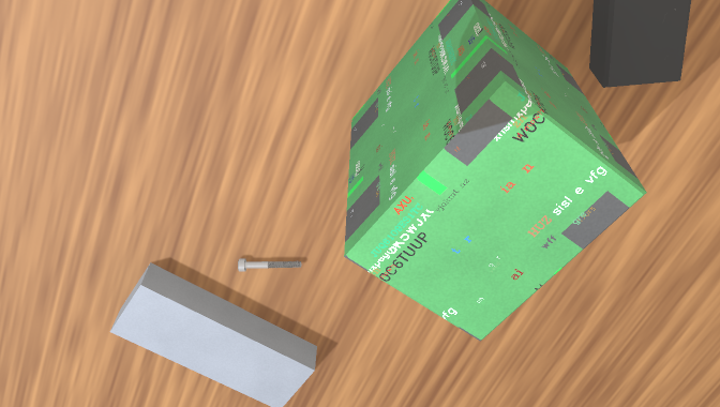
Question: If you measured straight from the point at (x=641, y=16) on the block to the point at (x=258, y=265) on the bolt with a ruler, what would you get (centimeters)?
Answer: Roughly 18.1 centimetres in a straight line.

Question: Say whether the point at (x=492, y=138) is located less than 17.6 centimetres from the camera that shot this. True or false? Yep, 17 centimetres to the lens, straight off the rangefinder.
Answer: True

